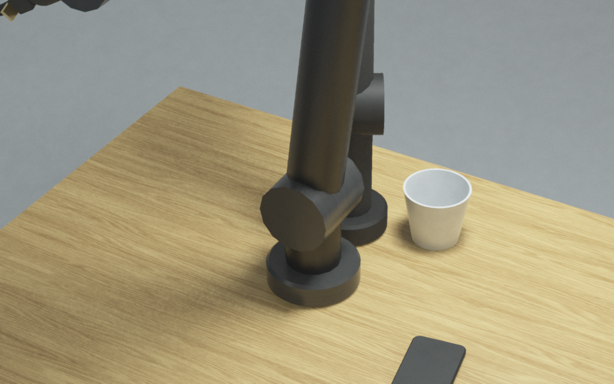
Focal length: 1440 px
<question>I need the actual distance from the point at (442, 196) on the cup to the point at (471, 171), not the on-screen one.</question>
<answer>Approx. 4.7 ft</answer>
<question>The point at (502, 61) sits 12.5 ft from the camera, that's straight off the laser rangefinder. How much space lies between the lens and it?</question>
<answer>12.5 ft</answer>
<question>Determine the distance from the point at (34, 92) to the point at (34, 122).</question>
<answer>Approx. 0.5 ft</answer>
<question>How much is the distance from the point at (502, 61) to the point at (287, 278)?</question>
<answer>Approx. 6.8 ft</answer>
